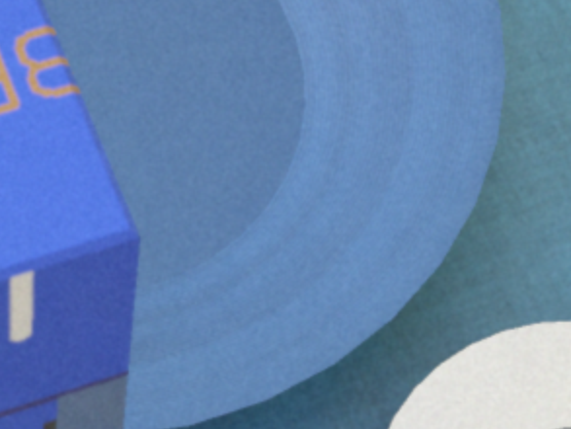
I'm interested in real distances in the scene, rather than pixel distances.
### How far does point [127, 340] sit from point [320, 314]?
184 mm

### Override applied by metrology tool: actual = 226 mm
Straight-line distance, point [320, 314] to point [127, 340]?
226 mm

